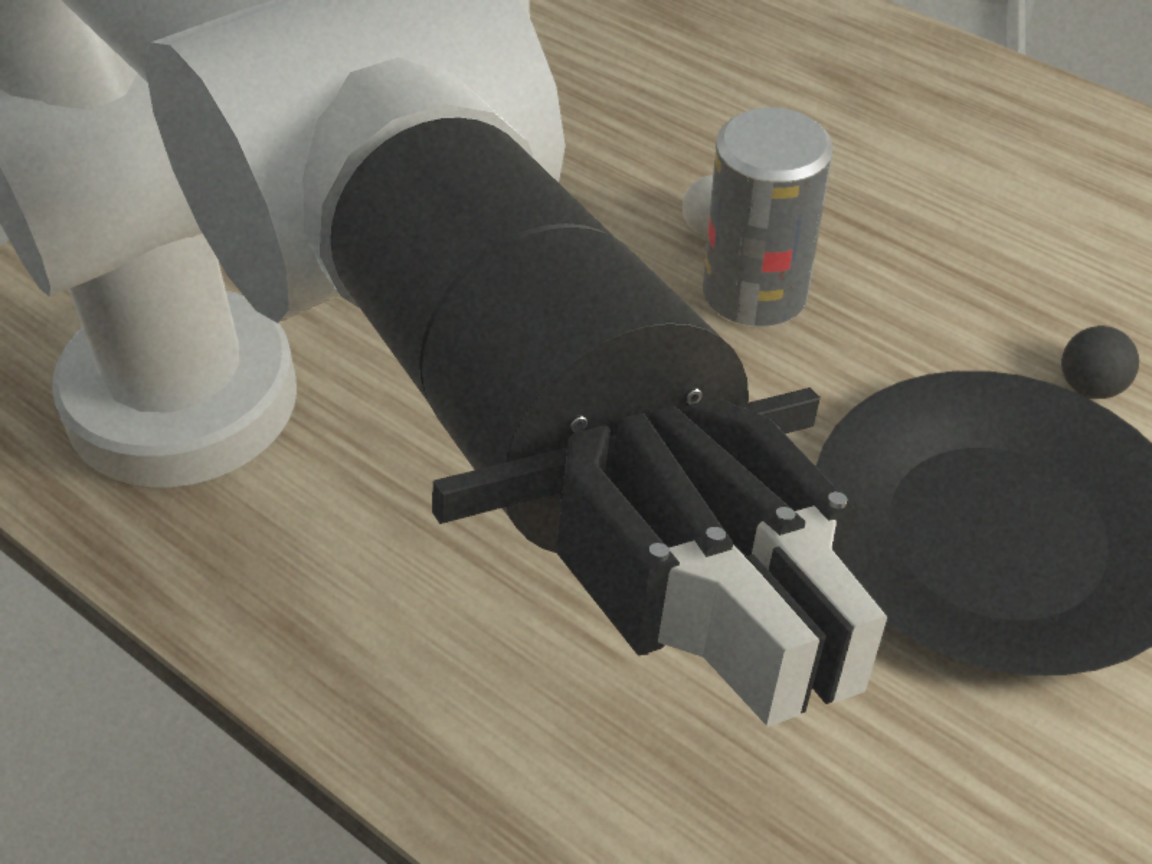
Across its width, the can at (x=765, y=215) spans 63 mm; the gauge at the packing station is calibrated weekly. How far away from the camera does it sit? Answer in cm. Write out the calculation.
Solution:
Physical size ≈ 6.3 cm (from the question)
Opposite edges: (710, 211), (819, 222)
Size in the image = √((819 − 710)² + (222 − 211)²) = 110 px
Focal length ≈ 1440 px
Depth = focal length × physical size / size in the image = 1440 × 6.3 / 110 = 82.5 cm
